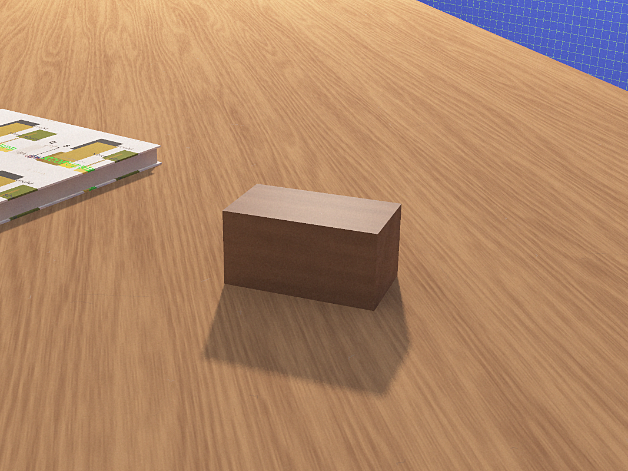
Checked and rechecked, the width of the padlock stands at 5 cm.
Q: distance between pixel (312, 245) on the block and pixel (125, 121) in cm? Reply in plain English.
It's about 29 cm.

